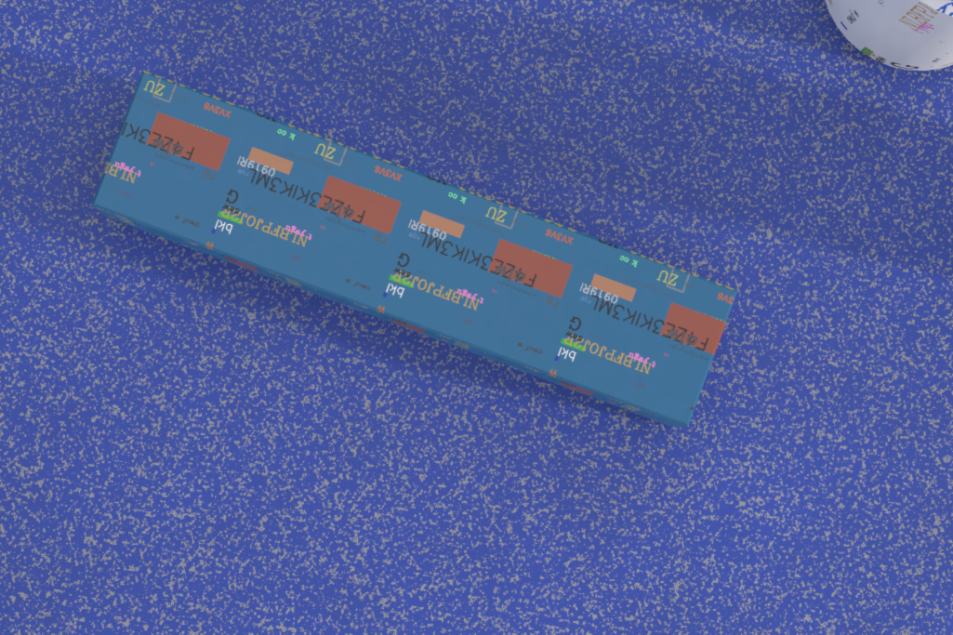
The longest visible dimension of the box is 19cm.
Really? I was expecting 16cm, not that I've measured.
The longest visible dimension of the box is 19cm.
